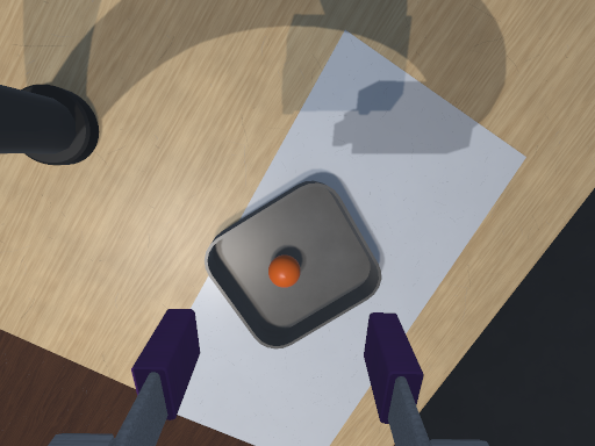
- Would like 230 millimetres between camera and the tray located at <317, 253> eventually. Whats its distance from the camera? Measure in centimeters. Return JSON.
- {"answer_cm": 42.8}
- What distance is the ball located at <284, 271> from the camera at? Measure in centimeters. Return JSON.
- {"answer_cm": 38.6}
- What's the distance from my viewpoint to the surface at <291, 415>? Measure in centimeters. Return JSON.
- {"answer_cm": 48.3}
